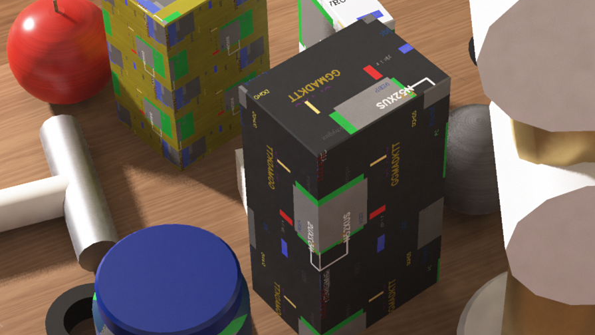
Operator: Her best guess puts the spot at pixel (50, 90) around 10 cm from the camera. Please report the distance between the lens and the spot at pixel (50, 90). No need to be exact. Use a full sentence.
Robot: The z-distance from the camera to the spot at pixel (50, 90) is 104 cm.
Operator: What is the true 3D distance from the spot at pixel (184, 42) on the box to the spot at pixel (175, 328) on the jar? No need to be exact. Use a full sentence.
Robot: Measured point to point, the spot at pixel (184, 42) on the box and the spot at pixel (175, 328) on the jar are 22 cm apart.
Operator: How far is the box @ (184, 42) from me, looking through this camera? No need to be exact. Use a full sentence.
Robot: The camera is separated from the box @ (184, 42) by 97 cm.
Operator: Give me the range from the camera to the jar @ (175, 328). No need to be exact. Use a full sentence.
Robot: The range from the camera to the jar @ (175, 328) is 81 cm.
